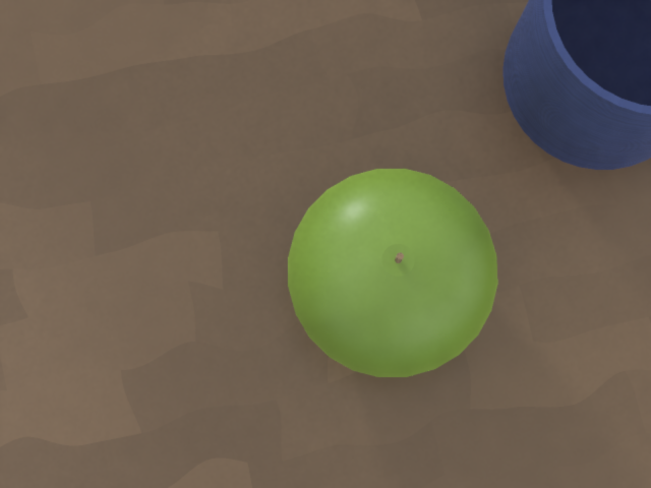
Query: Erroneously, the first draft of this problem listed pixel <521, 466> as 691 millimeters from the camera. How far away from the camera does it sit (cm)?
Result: 45.8
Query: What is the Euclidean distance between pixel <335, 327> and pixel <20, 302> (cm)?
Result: 14.7
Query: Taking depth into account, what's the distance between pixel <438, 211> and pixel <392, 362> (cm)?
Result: 5.8
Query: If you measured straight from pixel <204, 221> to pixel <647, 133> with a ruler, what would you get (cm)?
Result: 18.5
